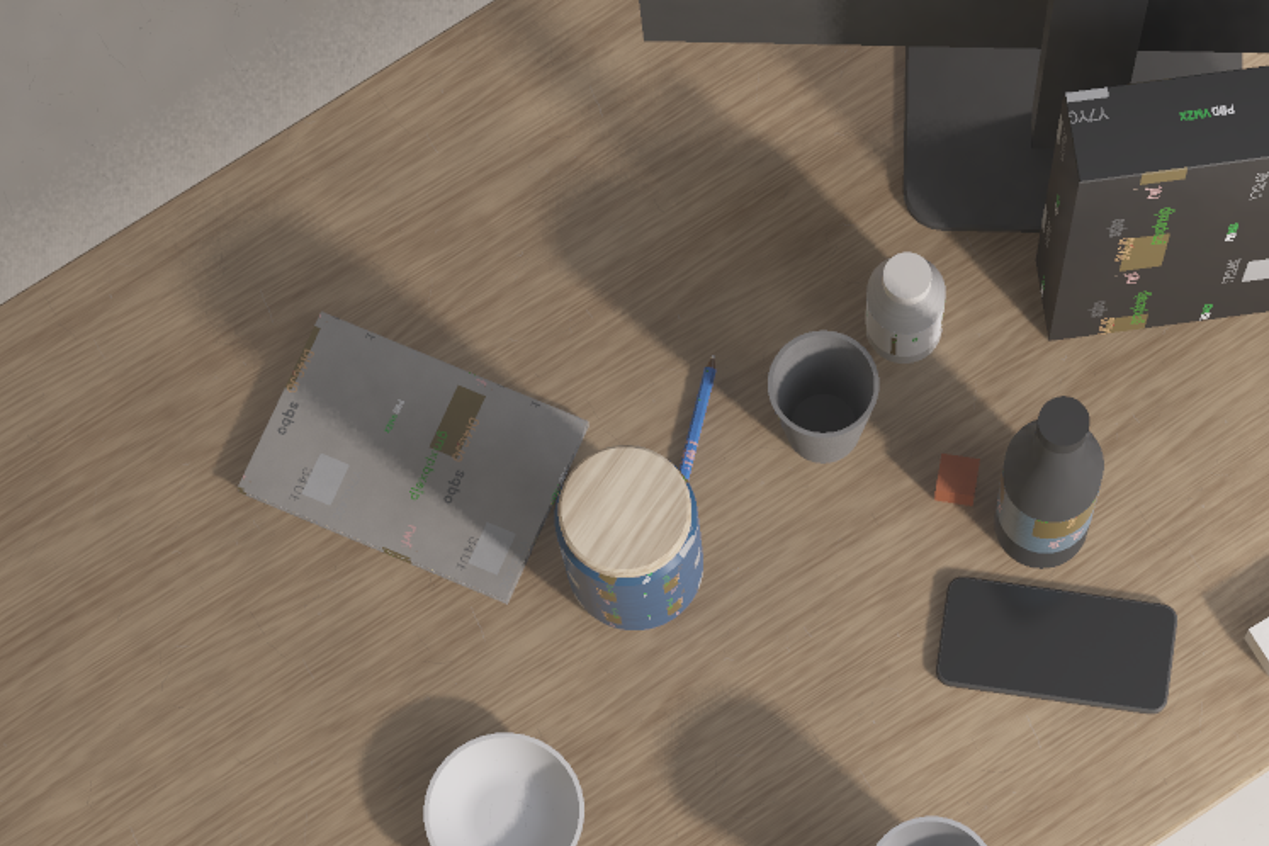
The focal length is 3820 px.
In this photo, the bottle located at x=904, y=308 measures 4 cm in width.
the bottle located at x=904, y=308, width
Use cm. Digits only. 4
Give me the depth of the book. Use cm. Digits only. 204
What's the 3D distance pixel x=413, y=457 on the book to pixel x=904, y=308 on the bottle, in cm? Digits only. 28
